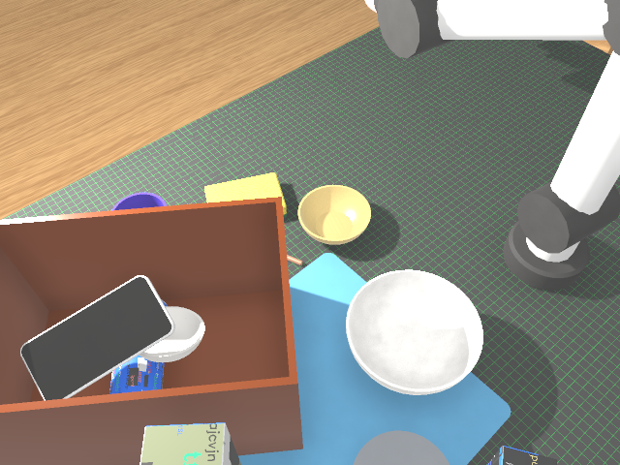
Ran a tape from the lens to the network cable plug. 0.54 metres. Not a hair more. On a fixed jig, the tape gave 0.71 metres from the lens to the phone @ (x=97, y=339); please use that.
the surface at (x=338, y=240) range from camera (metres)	0.909
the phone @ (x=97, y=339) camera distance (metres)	0.71
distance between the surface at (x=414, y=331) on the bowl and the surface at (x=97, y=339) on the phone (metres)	0.445
